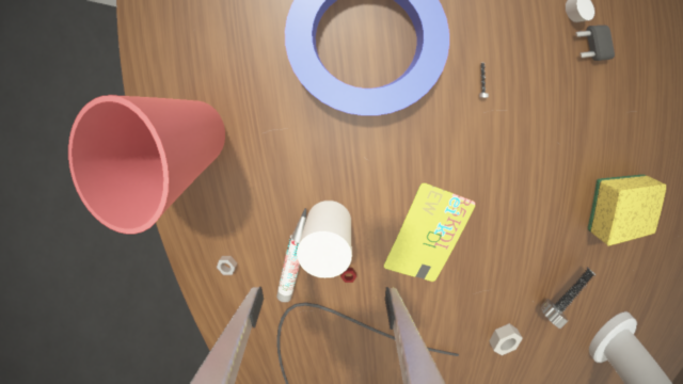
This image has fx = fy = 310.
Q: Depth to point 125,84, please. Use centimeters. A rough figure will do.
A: 22 cm
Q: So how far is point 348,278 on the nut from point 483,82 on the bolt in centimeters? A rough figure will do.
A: 20 cm
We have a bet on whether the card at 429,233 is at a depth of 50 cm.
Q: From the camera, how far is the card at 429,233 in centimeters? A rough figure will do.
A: 26 cm
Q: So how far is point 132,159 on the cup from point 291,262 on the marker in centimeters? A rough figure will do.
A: 15 cm
